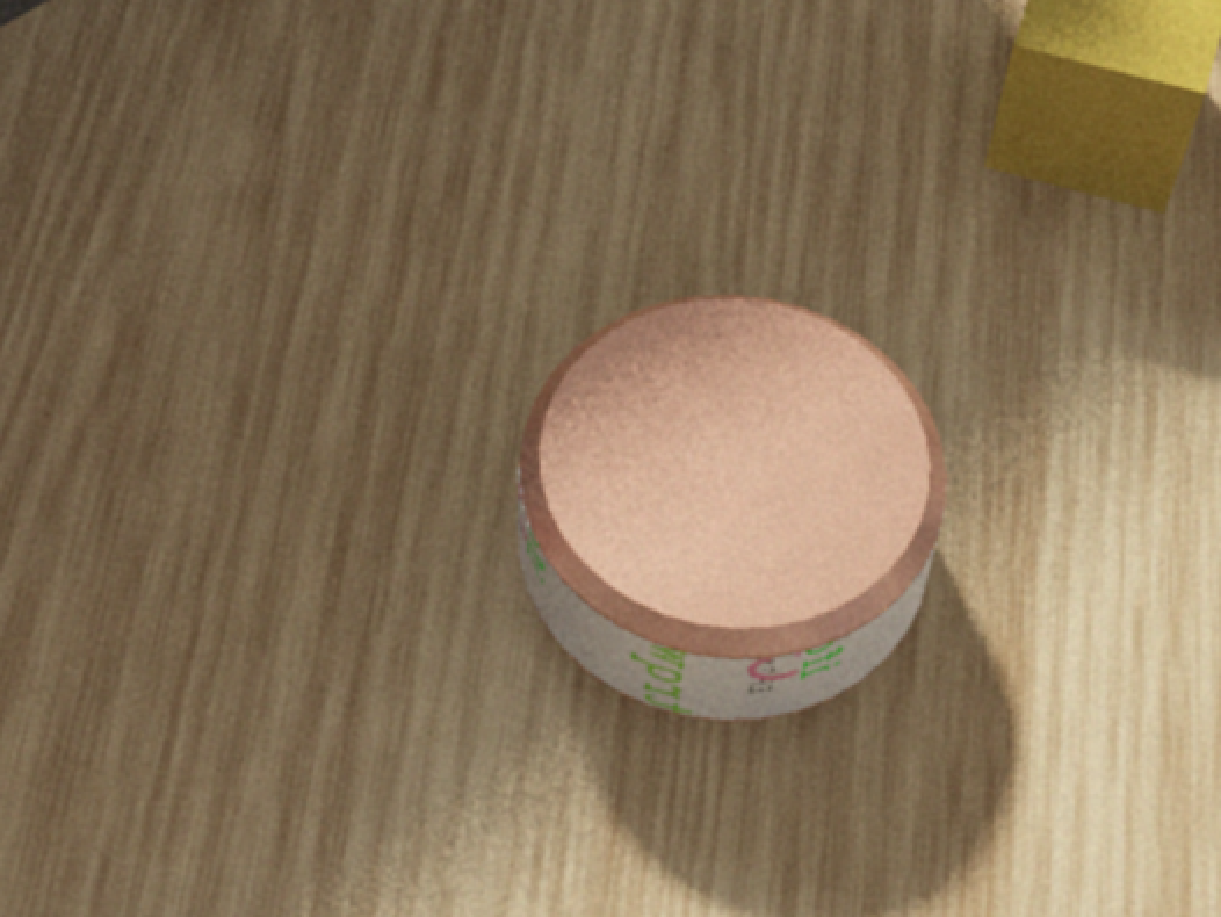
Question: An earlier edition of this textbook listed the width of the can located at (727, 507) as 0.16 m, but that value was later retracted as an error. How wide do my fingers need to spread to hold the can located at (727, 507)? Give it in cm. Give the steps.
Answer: Depth ≈ 53.0 cm
Opposite edges: (518, 508), (943, 508)
Size in pixels = 943 - 518 = 425 px
Focal length ≈ 2700 px
Actual size = depth * size in pixels / focal length = 53.0 * 425 / 2700 = 8.3 cm
